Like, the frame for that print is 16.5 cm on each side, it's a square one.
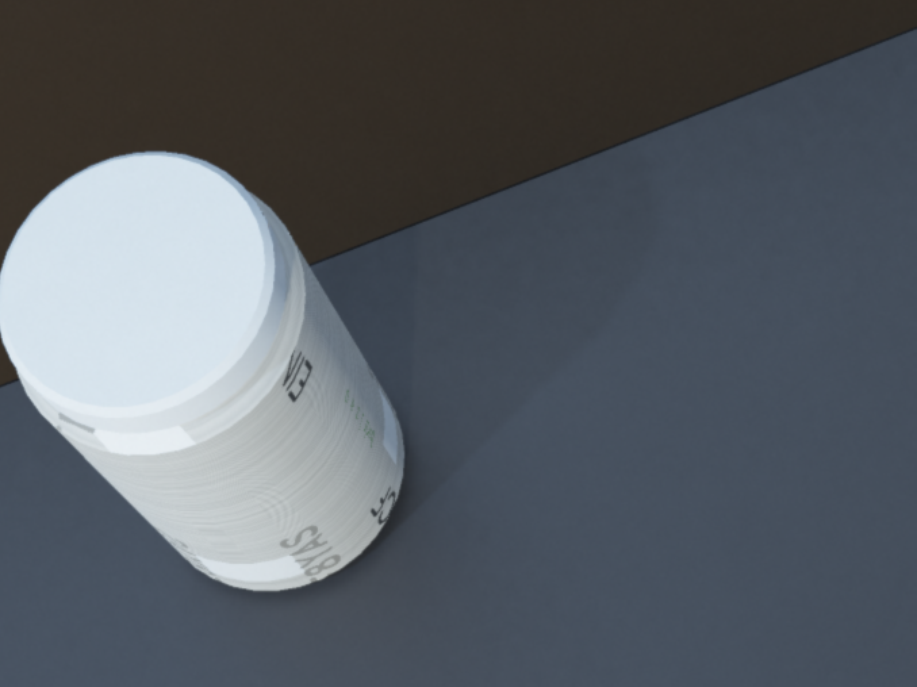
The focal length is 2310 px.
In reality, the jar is 7.7 cm wide.
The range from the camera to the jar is 56 cm.
